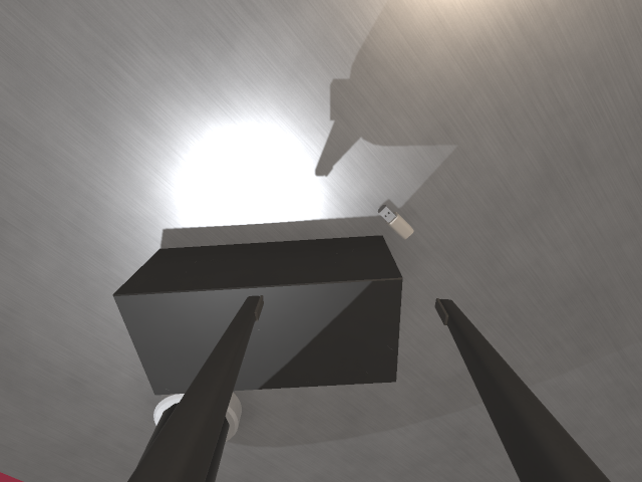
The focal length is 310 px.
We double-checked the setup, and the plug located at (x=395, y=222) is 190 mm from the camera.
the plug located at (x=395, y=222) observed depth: 190 mm
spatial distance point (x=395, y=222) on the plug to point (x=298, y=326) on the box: 86 mm
